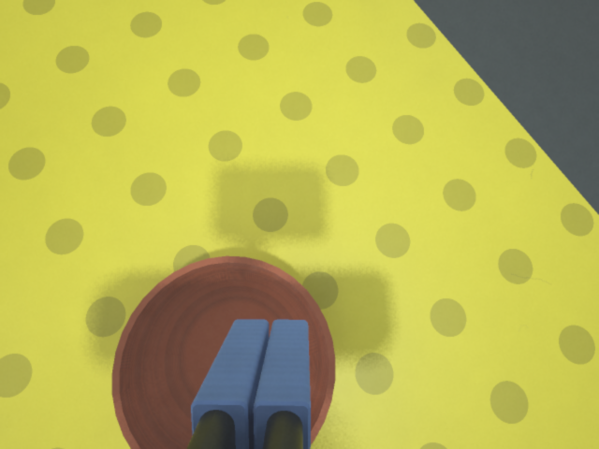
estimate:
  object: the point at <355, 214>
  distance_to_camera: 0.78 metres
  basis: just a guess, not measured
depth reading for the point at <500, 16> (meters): 1.021
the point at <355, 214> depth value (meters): 0.172
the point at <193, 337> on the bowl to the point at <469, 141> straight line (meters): 0.2
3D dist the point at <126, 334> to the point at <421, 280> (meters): 0.15
